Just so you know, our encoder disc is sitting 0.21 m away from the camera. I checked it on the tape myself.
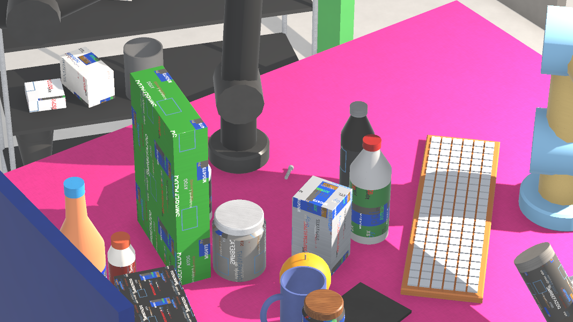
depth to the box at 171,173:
2.71 m.
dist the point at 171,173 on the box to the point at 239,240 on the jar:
0.16 m.
